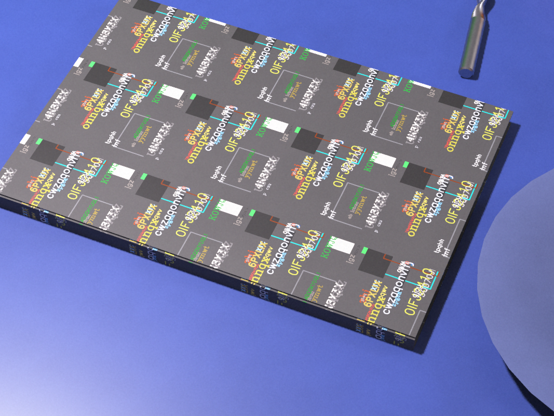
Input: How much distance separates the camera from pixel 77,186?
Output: 79.1 cm from the camera.
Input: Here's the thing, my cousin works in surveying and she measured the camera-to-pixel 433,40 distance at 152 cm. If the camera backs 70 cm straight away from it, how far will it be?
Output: It works out to 222 cm.
